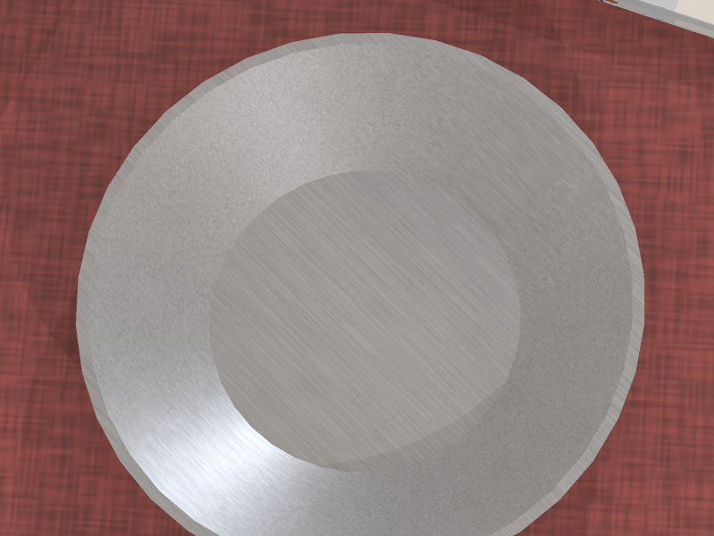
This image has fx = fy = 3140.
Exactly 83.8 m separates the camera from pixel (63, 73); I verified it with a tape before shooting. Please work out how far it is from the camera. That 83.8 m doesn't fit this picture. I'd estimate 83.8 centimetres.
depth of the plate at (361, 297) ~80.9 centimetres
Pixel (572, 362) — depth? ~79 centimetres
